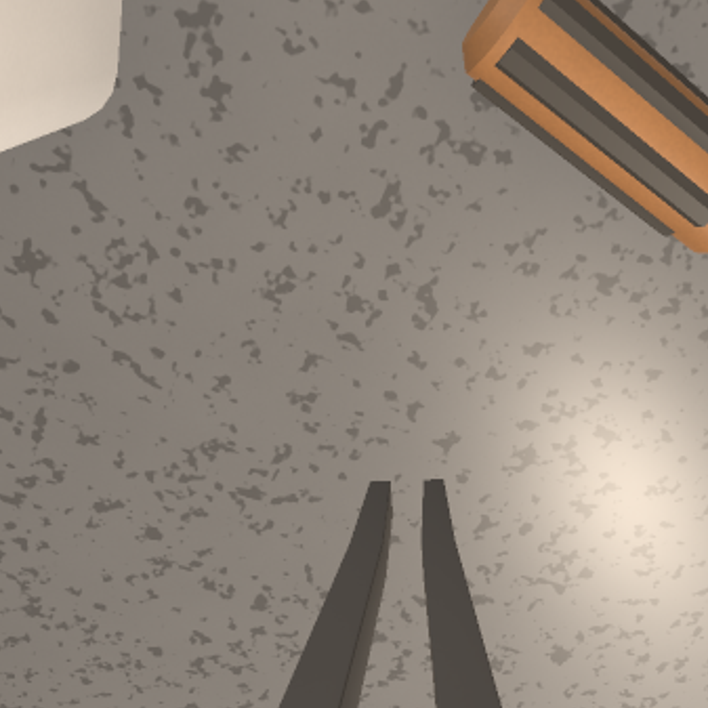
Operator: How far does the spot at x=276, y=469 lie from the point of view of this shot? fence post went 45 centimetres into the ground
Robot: 16.1 centimetres
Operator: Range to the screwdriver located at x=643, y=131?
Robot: 9.2 centimetres
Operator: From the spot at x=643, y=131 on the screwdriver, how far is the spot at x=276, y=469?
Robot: 11.2 centimetres
